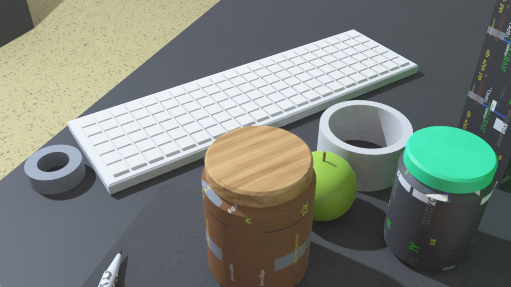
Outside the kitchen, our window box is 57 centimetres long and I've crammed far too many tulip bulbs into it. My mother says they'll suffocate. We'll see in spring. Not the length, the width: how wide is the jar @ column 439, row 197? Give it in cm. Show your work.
Depth: about 41.4 cm
Endpoints: (394, 180), (483, 215)
Apparent size = sqrt((483 - 394)^2 + (215 - 180)^2) = 96 px
Focal length: about 520 px
Physical size = depth * apparent size / focal length = 41.4 * 96 / 520 = 7.6 cm
